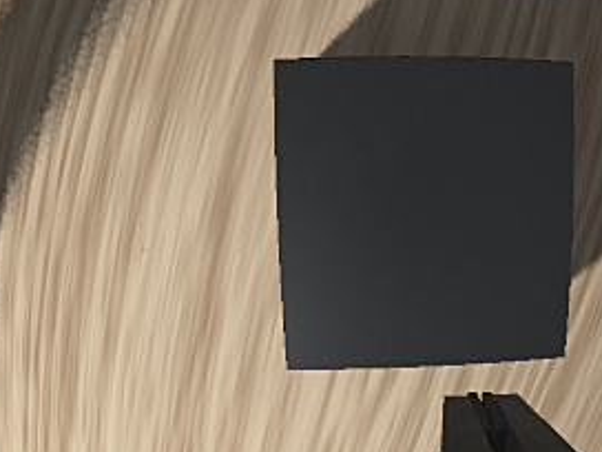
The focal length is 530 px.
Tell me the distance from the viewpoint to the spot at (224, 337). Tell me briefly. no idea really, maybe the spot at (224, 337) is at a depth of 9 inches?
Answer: Maybe 9.6 inches.
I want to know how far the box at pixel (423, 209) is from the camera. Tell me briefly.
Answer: Close to 6.7 inches.
